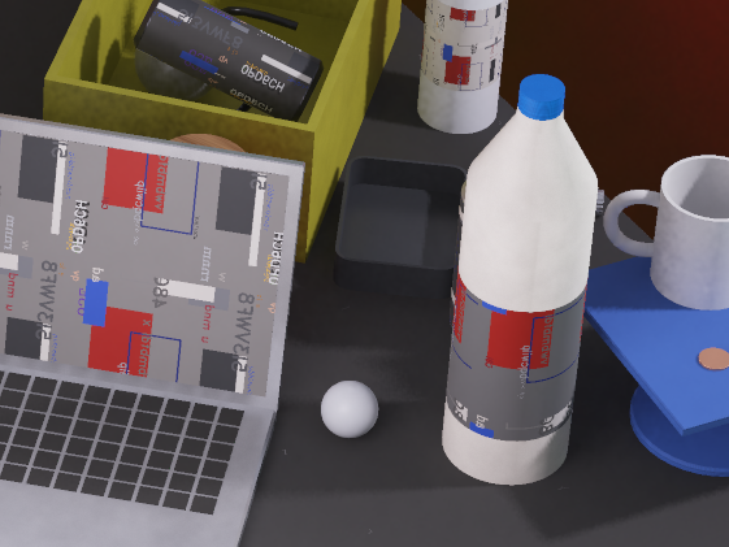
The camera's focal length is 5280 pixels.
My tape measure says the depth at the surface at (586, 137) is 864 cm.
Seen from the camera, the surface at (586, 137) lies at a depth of 864 cm.
